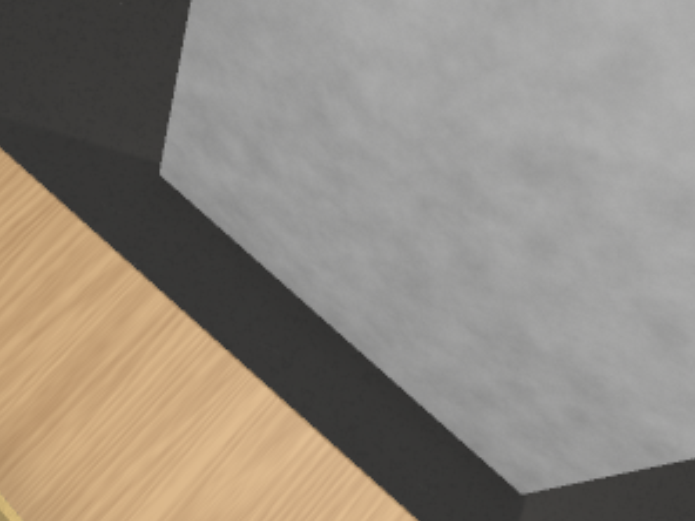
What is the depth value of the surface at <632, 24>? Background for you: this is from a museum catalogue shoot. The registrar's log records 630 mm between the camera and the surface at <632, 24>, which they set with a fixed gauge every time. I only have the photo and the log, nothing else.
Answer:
630 mm
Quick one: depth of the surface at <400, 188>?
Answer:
about 916 mm
